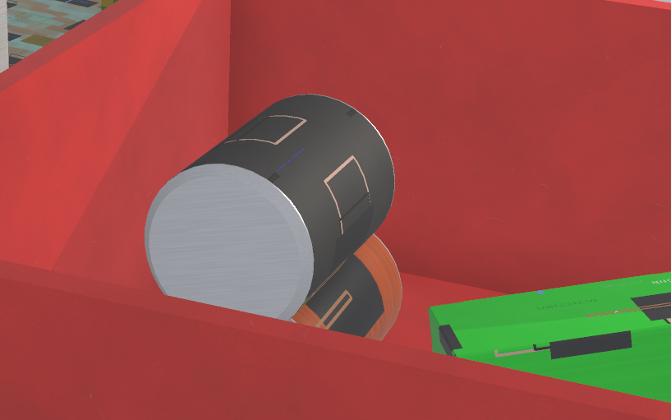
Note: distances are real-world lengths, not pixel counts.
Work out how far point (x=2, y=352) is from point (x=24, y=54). 3.527 meters.
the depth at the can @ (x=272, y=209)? 0.717 meters.
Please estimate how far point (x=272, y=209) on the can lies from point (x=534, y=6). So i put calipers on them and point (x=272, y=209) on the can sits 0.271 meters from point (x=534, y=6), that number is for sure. 0.271 meters.
